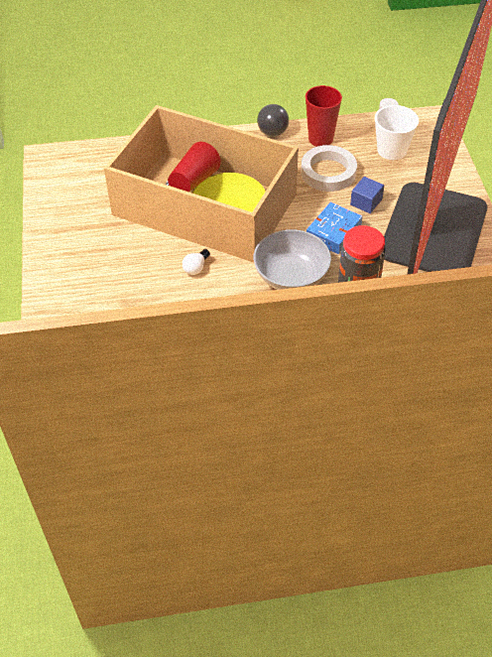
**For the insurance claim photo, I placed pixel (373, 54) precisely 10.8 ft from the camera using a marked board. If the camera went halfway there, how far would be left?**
5.4 ft.

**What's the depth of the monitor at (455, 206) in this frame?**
About 5.7 ft.

